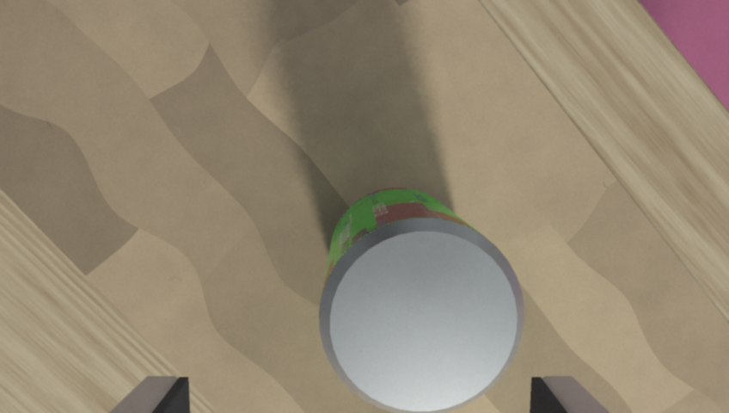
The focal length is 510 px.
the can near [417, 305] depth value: 0.177 meters
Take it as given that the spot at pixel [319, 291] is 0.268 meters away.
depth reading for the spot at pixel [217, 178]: 0.258 meters
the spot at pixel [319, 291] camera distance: 0.268 meters
